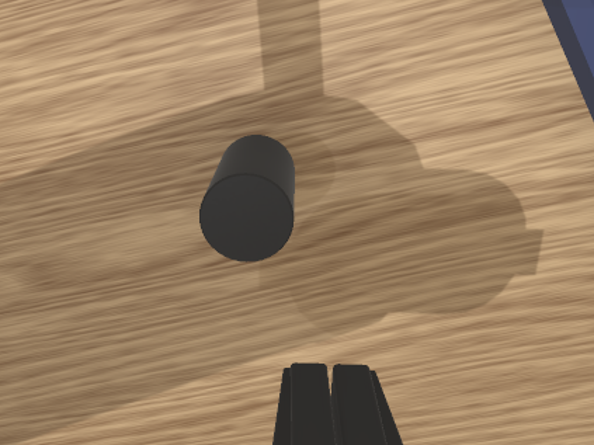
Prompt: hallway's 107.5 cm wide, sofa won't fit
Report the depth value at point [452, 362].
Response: approx. 19.1 cm

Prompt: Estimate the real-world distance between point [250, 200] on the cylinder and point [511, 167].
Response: approx. 7.8 cm

